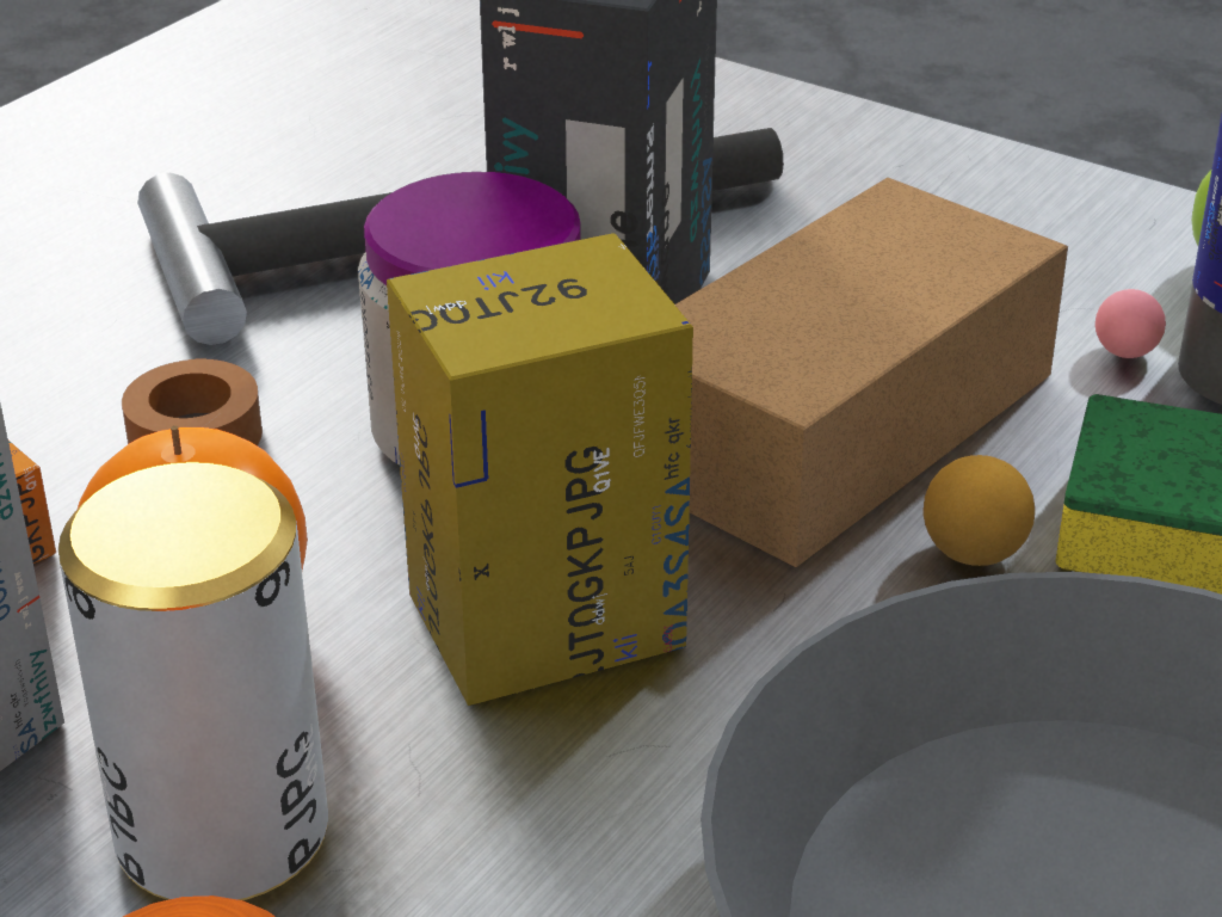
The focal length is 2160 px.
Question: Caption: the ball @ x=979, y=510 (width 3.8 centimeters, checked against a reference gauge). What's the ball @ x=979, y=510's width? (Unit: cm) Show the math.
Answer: True size ≈ 3.8 cm, as given
So the width is 3.8 cm.
